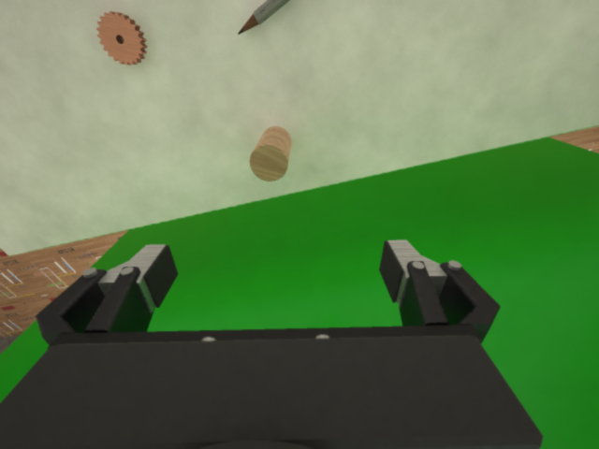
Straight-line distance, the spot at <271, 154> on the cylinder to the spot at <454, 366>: 190 mm.
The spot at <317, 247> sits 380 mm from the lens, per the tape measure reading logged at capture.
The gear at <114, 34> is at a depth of 227 mm.
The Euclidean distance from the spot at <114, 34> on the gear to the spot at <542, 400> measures 437 mm.
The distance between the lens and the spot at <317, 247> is 380 mm.
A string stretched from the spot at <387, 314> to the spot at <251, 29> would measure 295 mm.
